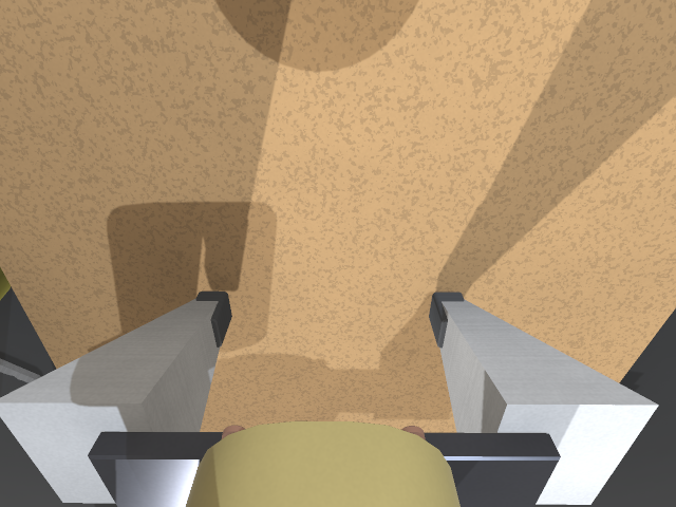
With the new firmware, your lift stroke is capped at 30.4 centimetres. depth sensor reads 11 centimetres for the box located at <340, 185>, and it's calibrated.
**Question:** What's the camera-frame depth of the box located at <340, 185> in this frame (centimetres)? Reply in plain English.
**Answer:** 11 centimetres, going by the figure you gave.

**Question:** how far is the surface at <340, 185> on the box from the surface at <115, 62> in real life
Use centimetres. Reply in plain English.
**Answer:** 6.3 centimetres

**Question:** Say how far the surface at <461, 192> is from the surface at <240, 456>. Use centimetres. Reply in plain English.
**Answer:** It comes to 8.7 centimetres.

